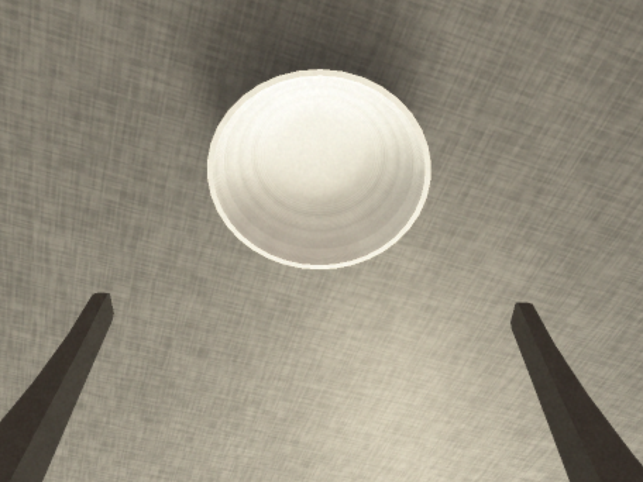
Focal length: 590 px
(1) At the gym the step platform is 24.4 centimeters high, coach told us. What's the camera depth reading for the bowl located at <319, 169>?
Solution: 33.5 centimeters
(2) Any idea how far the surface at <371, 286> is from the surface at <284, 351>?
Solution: 8.4 centimeters
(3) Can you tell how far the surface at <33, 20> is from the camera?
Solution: 29.4 centimeters
